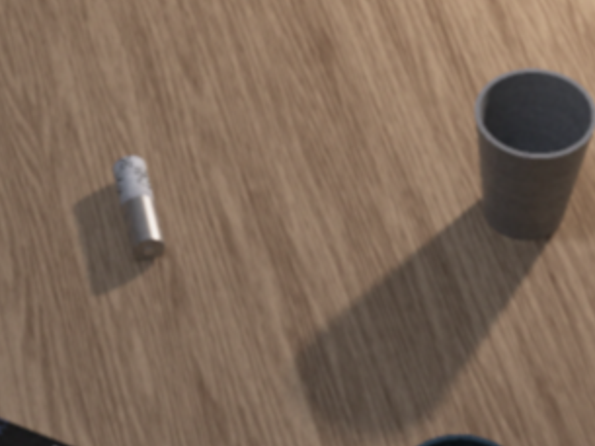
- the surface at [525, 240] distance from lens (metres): 1.37
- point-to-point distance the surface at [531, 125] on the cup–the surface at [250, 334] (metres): 0.22
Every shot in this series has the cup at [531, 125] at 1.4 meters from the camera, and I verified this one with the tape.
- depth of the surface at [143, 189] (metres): 1.4
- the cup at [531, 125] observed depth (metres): 1.4
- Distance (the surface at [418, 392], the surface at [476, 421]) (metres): 0.04
